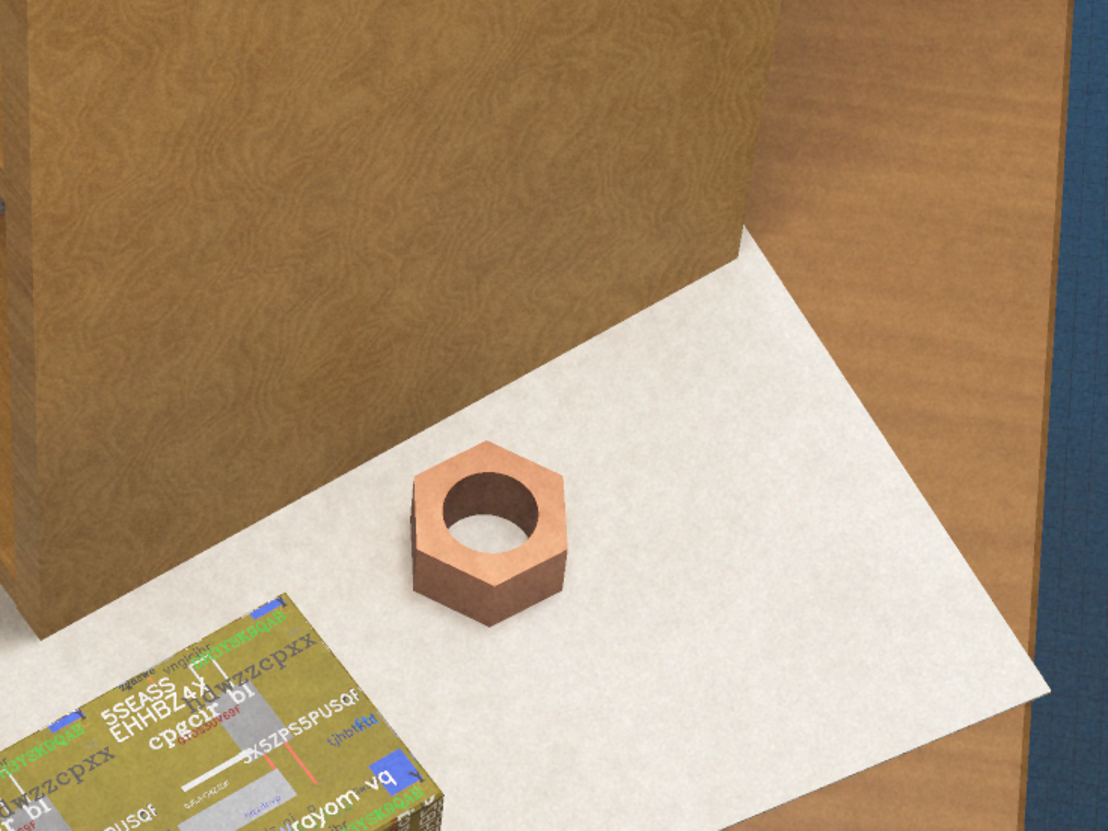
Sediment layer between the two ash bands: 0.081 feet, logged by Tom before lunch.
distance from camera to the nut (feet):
4.4
